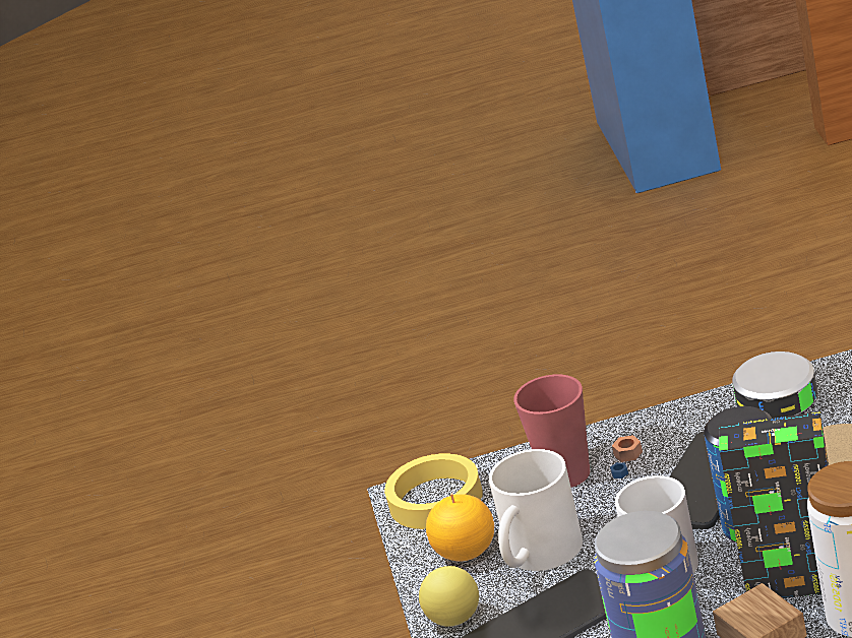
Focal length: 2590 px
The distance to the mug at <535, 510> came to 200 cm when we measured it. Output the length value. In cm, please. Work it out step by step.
Depth = 200.0 cm (from the question)
Edge pixels: (520, 451), (546, 569)
Size in pixels = sqrt((546 - 520)^2 + (569 - 451)^2) = 121 px
True size = depth * size in pixels / focal length = 200.0 * 121 / 2590 = 9.3 cm
